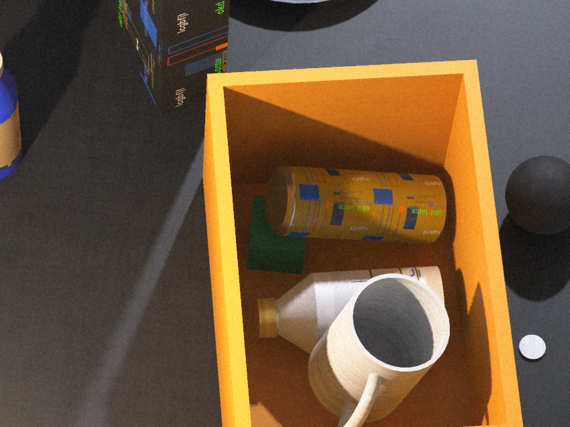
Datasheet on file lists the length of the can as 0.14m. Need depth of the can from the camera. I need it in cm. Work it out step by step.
Real size = 14.0 cm (given)
Edge pixels: (264, 199), (448, 211)
Size in pixels = √((448 − 264)² + (211 − 199)²) = 184 px
Focal length ≈ 2890 px
Depth = focal length × real size ÷ size in pixels = 2890 × 14.0 ÷ 184 = 219.9 cm
